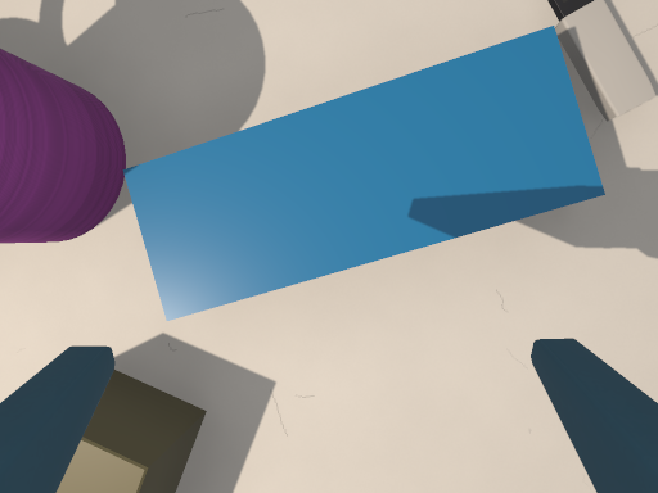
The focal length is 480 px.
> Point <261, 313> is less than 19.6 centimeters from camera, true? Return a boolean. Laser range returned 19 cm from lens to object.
True
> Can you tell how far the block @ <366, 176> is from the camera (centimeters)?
15.5
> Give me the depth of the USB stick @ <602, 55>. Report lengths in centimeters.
16.4
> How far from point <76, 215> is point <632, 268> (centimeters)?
20.6
